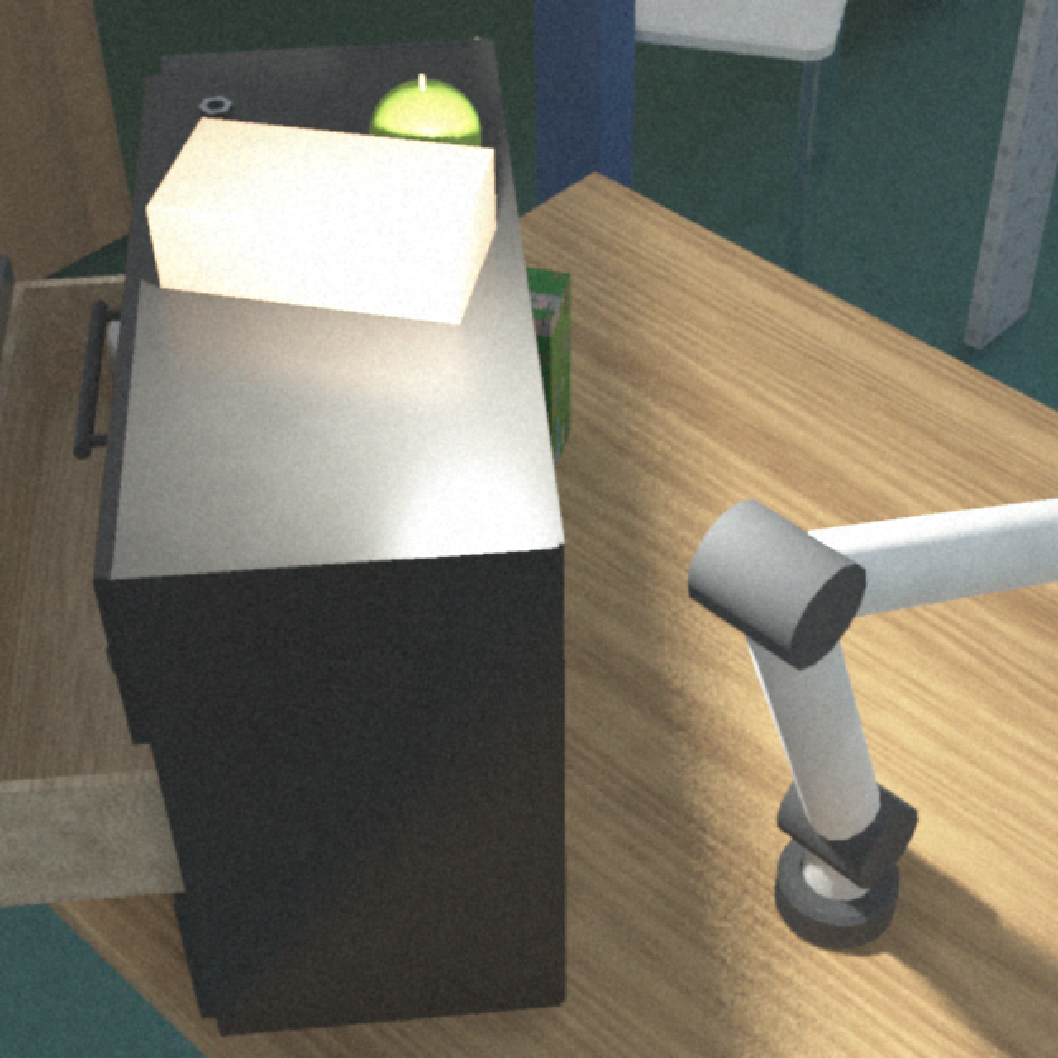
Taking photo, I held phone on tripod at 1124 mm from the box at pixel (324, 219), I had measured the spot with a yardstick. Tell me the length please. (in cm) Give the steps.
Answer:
Depth = 112.4 cm (your figure)
Opposite edges: (151, 200), (491, 238)
Apparent size = √((491 − 151)² + (238 − 200)²) = 342 px
Focal length ≈ 1920 px
Physical size = depth × apparent size ÷ focal length = 112.4 × 342 ÷ 1920 = 20.0 cm
